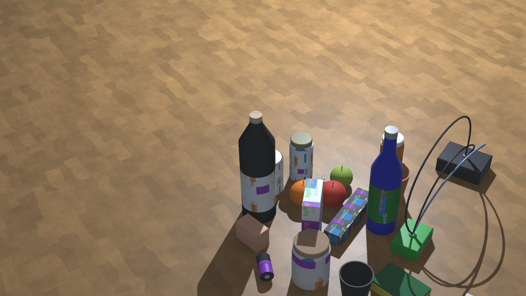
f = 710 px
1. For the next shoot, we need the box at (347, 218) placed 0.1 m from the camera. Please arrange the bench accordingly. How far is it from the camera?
1.76 m
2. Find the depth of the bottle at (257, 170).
1.69 m
